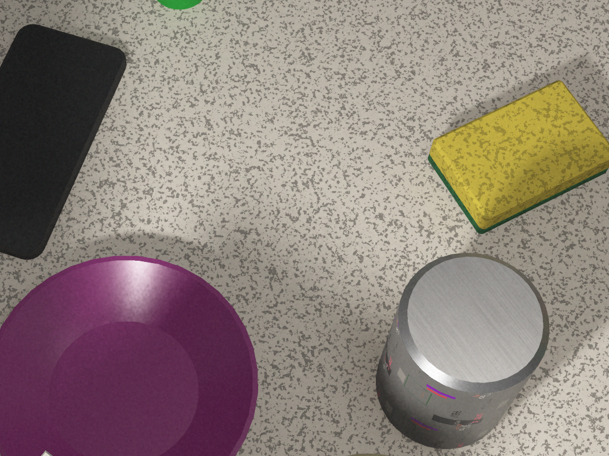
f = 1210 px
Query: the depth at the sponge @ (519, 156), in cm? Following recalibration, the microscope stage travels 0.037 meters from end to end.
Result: The sponge @ (519, 156) sits about 72.9 cm away.
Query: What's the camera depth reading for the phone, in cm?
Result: 75.9 cm from the camera.
